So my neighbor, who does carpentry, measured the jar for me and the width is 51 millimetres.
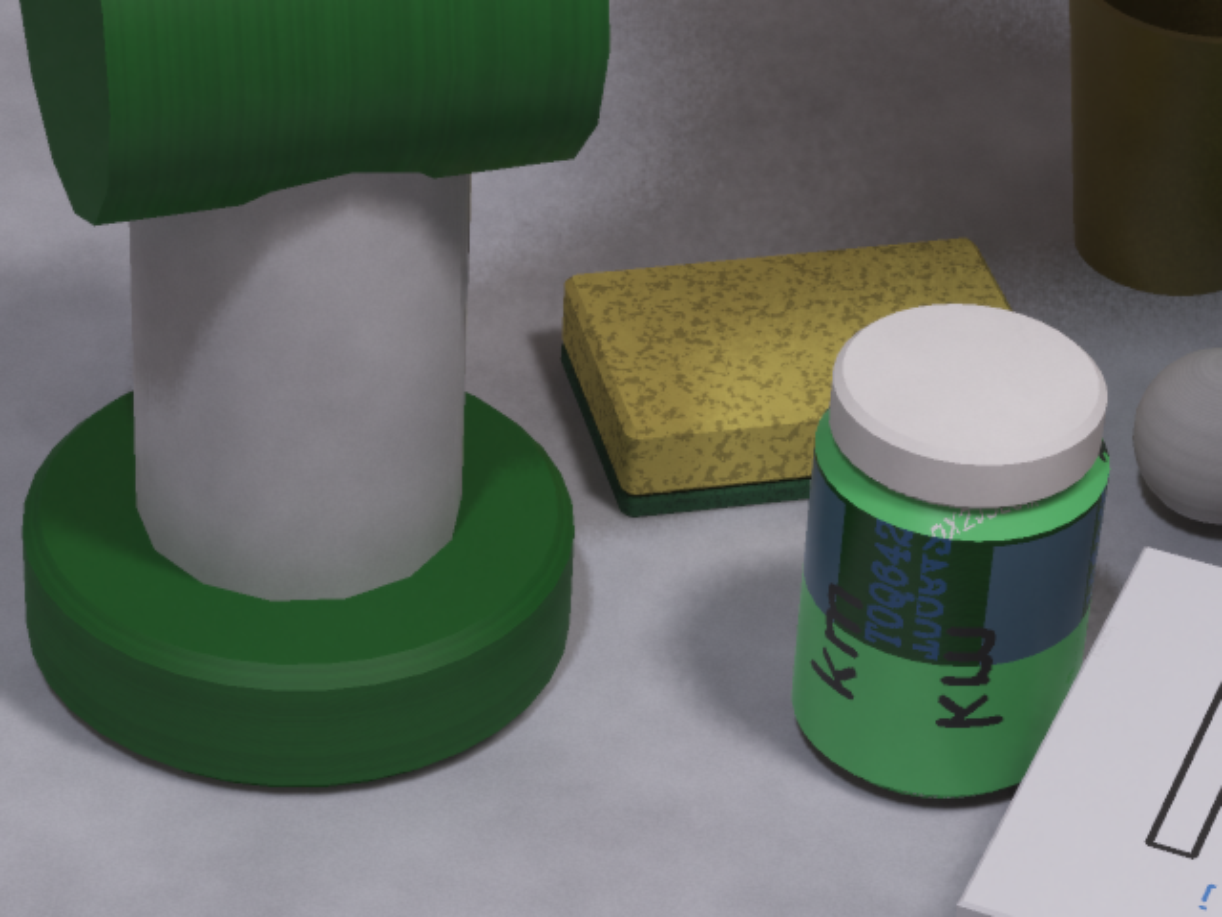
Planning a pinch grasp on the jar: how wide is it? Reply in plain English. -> Using the given value, 51 millimetres.
